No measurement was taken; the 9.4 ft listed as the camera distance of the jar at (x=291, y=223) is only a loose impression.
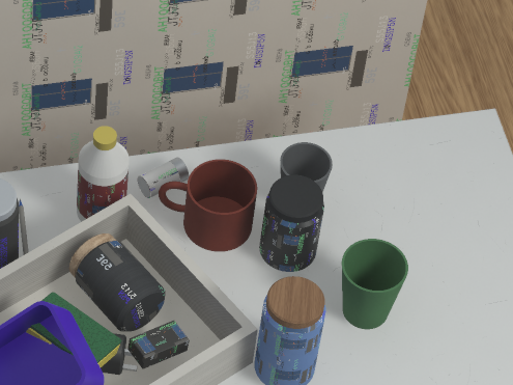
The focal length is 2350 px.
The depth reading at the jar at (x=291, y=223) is 9.8 ft.
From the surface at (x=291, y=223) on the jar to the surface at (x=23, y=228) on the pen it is 1.2 ft.
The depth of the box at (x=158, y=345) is 9.6 ft.
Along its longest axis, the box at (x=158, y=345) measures 0.2 ft.
